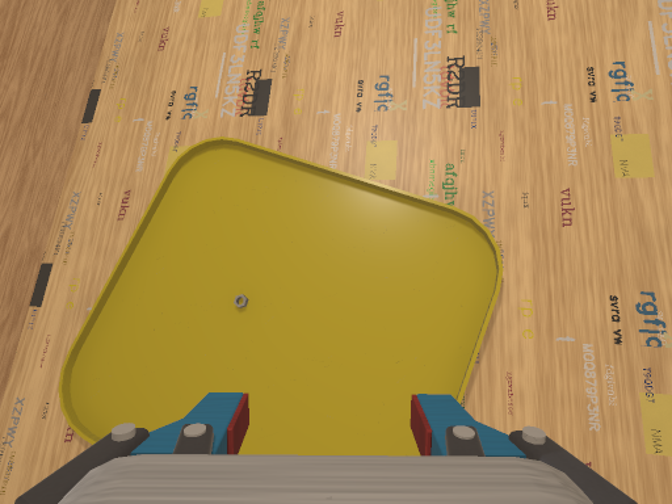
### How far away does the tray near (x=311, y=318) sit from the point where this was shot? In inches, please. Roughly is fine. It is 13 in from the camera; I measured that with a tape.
13

